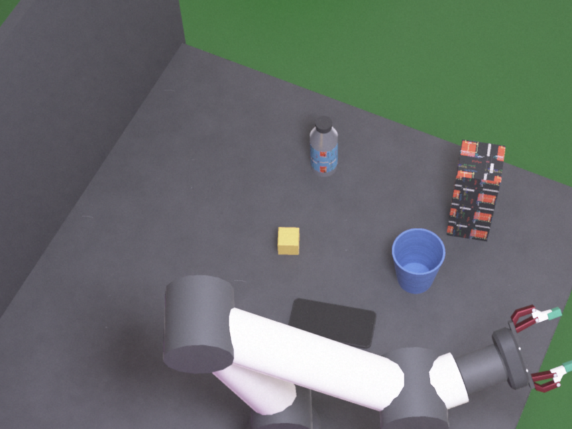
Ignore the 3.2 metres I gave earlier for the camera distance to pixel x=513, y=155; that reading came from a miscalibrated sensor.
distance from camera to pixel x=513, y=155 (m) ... 3.28
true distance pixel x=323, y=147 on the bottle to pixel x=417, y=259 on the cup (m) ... 0.26
